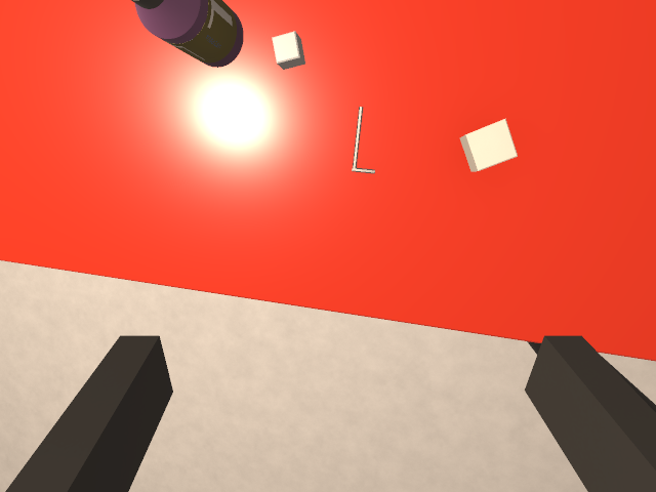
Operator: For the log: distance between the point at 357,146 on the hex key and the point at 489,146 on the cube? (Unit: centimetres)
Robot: 11.3 cm
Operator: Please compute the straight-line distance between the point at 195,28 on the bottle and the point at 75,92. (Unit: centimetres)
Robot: 19.9 cm
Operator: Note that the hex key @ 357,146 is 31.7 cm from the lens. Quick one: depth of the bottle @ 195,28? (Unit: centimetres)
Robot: 25.9 cm
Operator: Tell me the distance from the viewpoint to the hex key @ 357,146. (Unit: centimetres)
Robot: 31.7 cm
